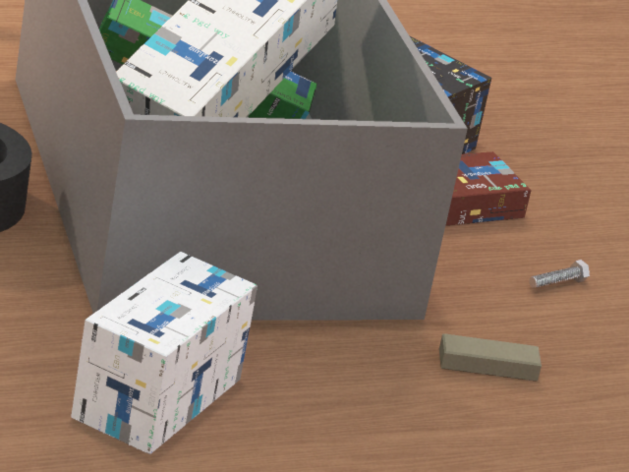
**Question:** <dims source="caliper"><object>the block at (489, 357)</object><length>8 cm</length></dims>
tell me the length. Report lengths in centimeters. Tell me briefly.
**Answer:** 8 cm, going by the figure you gave.

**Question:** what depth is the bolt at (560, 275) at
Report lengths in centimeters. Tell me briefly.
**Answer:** The depth is 202 cm.

